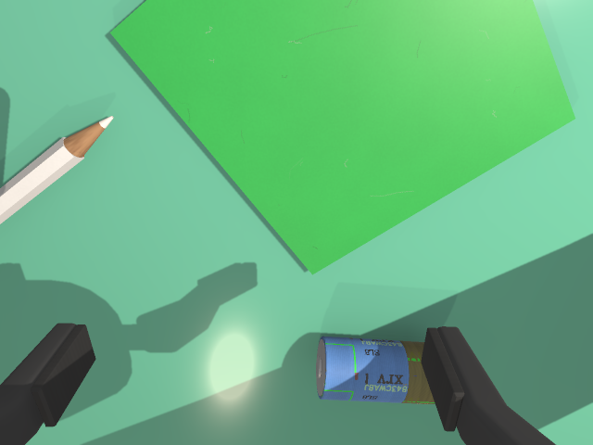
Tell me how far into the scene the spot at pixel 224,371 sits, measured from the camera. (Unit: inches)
7.7 in
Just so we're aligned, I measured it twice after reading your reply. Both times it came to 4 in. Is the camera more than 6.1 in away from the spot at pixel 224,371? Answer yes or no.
no
